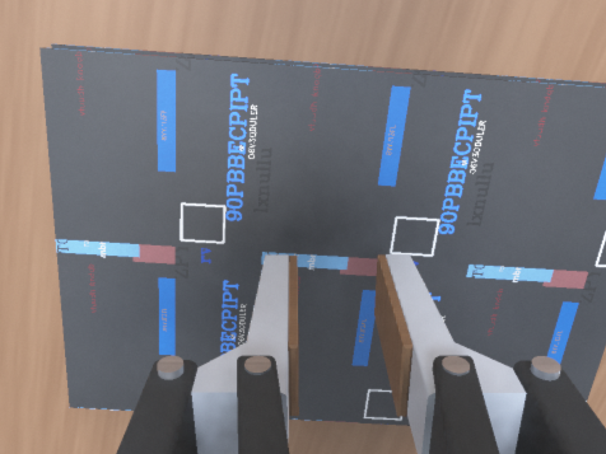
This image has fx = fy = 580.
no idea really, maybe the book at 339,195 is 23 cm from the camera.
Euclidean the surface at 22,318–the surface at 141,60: 9.9 cm
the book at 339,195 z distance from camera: 16.5 cm
